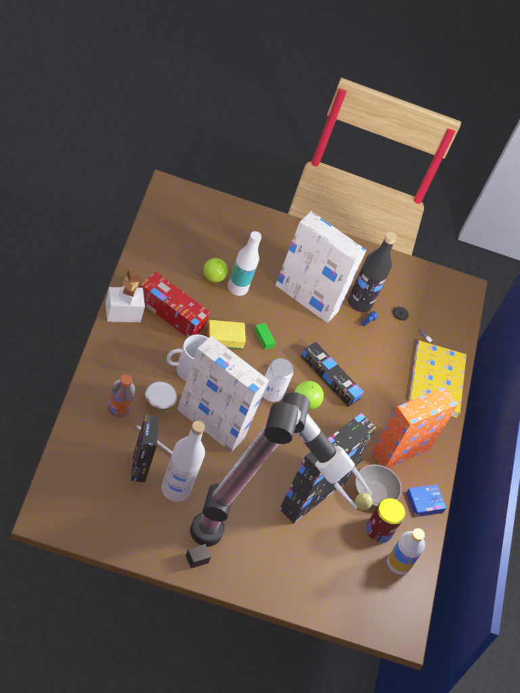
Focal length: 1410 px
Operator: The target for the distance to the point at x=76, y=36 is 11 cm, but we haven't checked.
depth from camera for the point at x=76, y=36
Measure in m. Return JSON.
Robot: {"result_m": 5.65}
